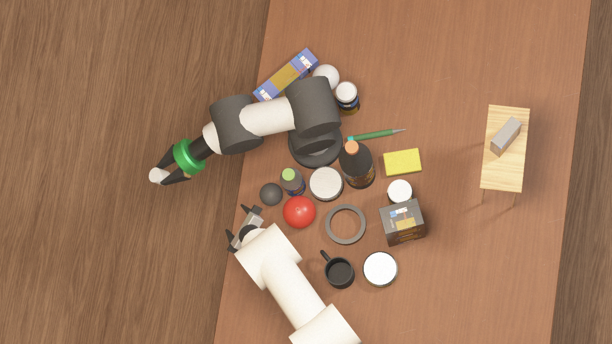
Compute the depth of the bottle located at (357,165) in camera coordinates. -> 319 centimetres
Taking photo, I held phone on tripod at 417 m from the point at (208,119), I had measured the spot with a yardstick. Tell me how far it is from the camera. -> I think there's been a mix-up: it looks like 417 centimetres, not 417 m.
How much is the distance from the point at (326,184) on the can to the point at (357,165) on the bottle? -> 20 centimetres
